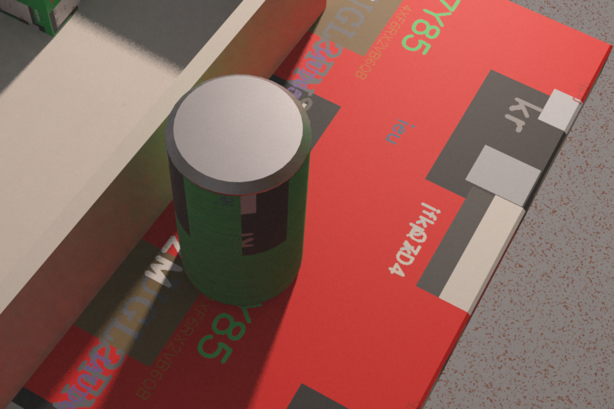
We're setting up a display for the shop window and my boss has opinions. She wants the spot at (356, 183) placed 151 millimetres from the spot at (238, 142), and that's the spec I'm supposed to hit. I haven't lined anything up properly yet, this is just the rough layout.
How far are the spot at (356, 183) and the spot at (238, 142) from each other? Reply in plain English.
I'd say 149 millimetres.
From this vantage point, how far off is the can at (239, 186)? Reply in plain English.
Depth: 457 millimetres.
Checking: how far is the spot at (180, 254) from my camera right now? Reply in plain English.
Roughly 575 millimetres from the viewpoint.
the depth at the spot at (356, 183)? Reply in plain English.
The camera is 603 millimetres from the spot at (356, 183).
